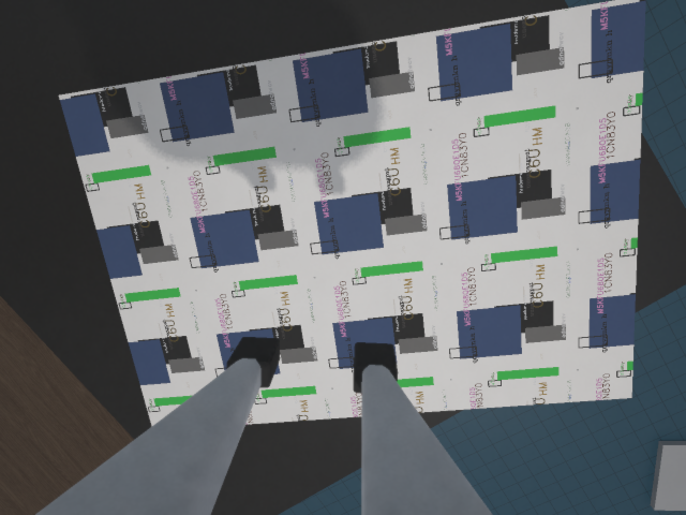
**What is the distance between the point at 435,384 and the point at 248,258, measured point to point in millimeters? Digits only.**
134

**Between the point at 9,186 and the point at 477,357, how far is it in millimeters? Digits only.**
290

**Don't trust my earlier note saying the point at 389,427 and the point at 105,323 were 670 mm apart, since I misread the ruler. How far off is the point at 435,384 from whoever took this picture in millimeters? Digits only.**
245

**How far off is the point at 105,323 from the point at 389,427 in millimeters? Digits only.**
235

